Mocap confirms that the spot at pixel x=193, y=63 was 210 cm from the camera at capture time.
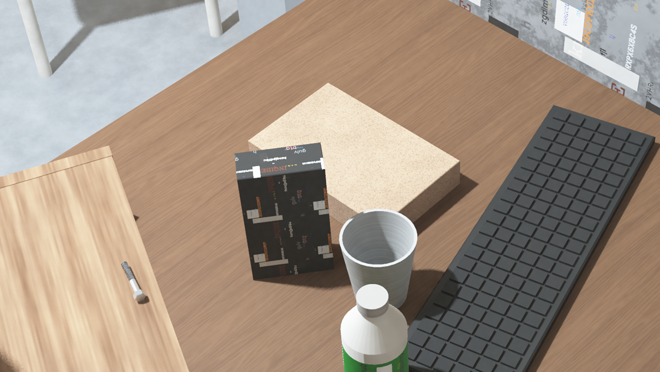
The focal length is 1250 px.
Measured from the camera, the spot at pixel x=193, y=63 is 210 cm away.
